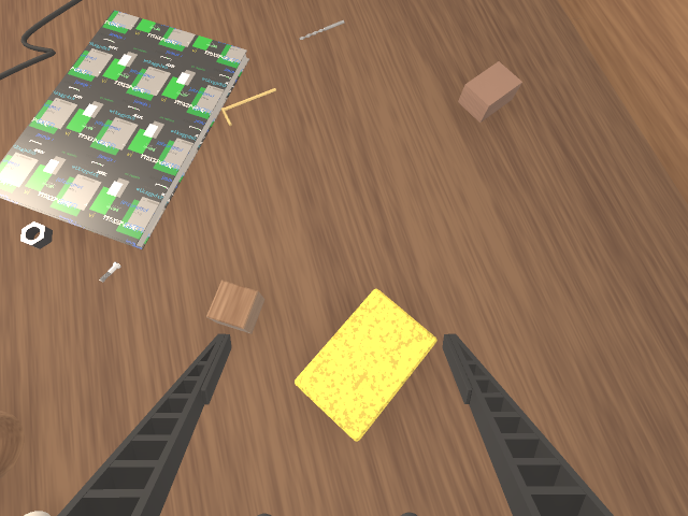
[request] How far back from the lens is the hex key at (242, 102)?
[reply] 392 mm
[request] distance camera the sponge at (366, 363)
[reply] 290 mm
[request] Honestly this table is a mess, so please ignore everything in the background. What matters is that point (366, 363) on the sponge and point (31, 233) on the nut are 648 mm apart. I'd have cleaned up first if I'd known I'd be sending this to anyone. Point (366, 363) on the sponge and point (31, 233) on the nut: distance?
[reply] 648 mm
